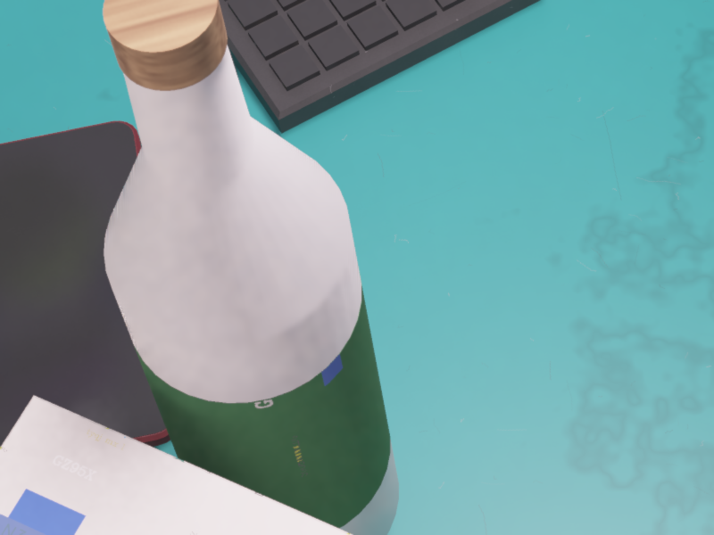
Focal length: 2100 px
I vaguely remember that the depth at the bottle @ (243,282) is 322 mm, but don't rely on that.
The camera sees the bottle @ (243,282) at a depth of 609 mm.
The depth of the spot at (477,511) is 789 mm.
